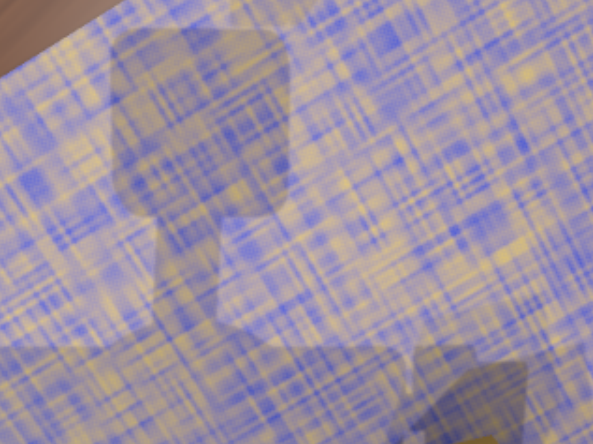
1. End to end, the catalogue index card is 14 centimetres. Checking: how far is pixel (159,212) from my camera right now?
about 20.4 centimetres
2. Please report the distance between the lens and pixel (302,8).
about 20 centimetres
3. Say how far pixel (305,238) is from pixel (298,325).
about 2.5 centimetres
